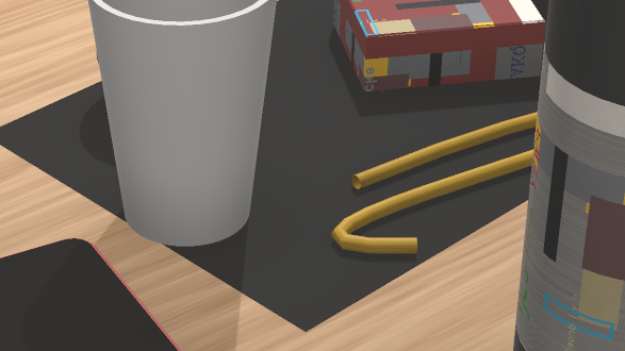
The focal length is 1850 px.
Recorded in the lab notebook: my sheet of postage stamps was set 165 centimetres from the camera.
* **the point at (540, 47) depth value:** 88 centimetres.
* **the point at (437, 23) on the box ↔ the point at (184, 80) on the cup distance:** 19 centimetres.
